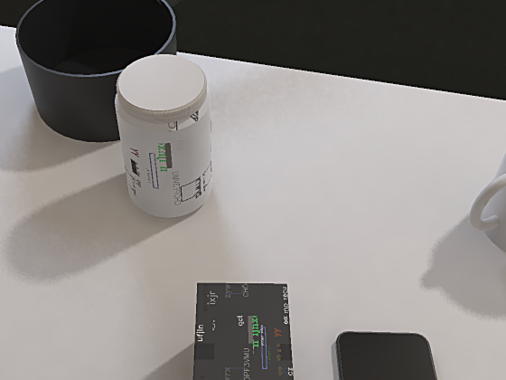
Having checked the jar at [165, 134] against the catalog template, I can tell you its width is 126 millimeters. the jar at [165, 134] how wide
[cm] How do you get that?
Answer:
Physical span ≈ 12.6 cm (as stated)
So the width is 12.6 cm.
